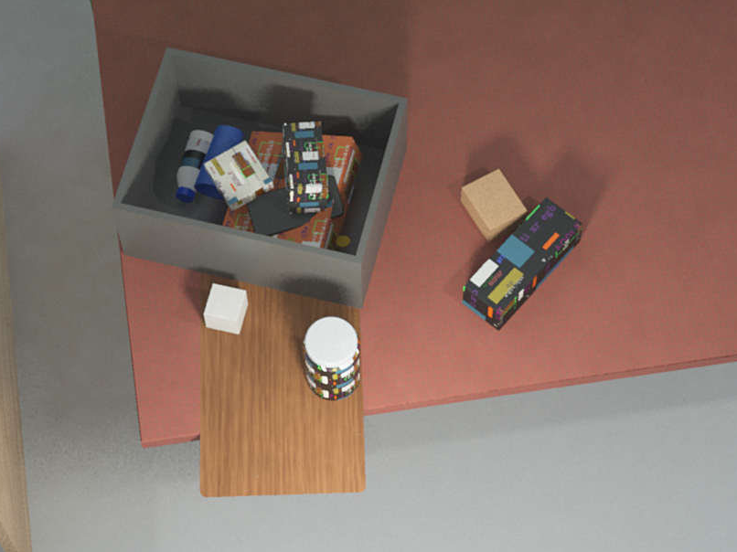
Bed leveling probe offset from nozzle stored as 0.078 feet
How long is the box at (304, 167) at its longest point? 0.5 feet.
